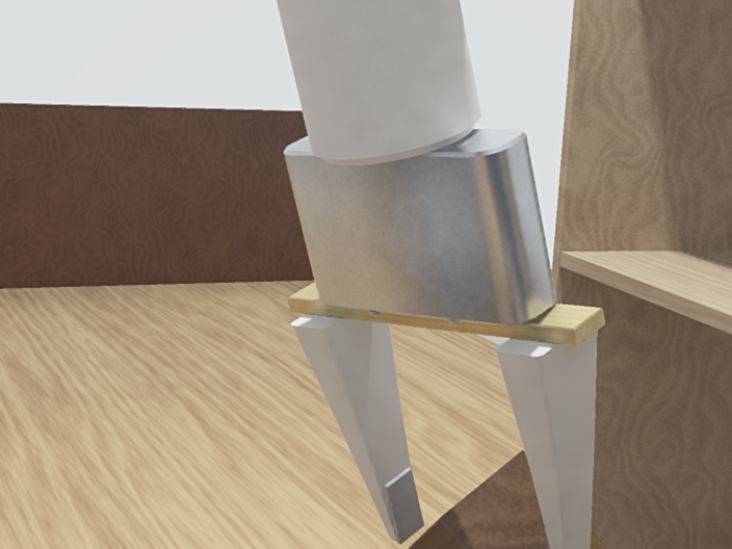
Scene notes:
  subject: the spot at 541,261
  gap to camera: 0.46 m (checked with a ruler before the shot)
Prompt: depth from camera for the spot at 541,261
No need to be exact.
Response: 0.46 m

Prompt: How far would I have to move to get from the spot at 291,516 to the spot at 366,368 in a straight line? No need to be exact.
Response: 0.54 m

